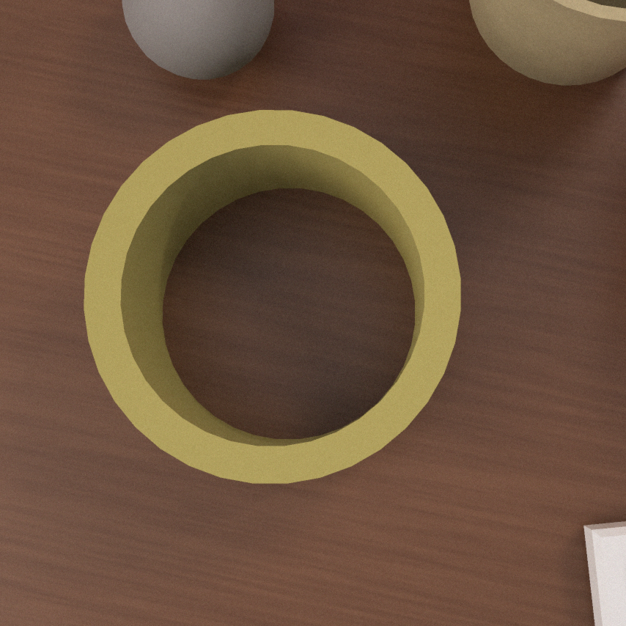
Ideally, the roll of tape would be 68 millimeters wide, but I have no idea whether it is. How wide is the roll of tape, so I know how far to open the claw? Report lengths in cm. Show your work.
Depth ≈ 23.6 cm
Opposite edges: (84, 296), (459, 296)
Apparent span = 459 − 84 = 375 px
Focal length ≈ 950 px
Actual span = depth × apparent span / focal length = 23.6 × 375 / 950 = 9.3 cm
